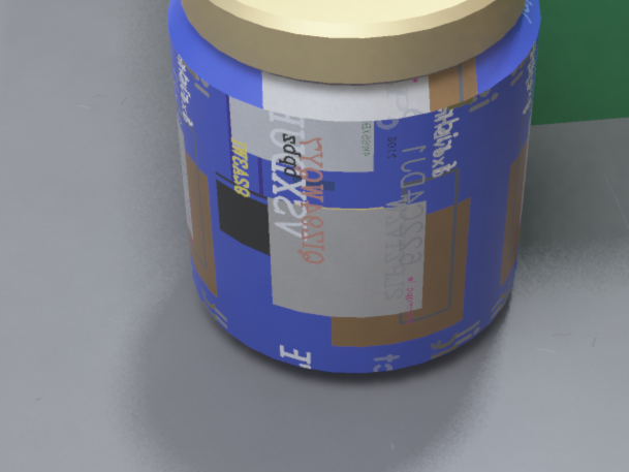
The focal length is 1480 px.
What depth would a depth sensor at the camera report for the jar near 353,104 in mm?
296 mm

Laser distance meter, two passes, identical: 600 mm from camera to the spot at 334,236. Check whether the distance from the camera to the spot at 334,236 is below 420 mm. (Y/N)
N

